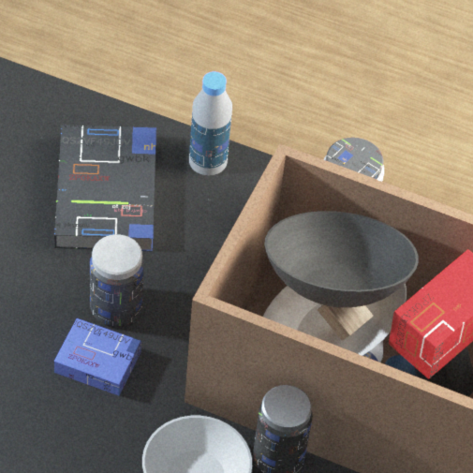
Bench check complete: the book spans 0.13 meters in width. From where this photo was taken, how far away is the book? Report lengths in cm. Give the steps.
Real size = 13.0 cm (given)
Edge pixels: (58, 186), (153, 189)
Size in pixels = √((153 − 58)² + (189 − 186)²) = 95 px
Focal length ≈ 1920 px
Depth = focal length × real size ÷ size in pixels = 1920 × 13.0 ÷ 95 = 262.7 cm
